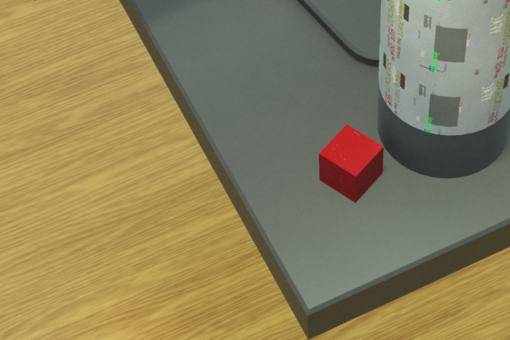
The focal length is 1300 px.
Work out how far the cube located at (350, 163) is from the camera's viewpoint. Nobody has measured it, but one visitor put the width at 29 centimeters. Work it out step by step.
True size ≈ 3.4 cm
Edges: (325, 147), (376, 179)
Apparent size = sqrt((376 - 325)^2 + (179 - 147)^2) = 60 px
Distance = focal length * true size / apparent size = 1300 * 3.4 / 60 = 73.7 cm
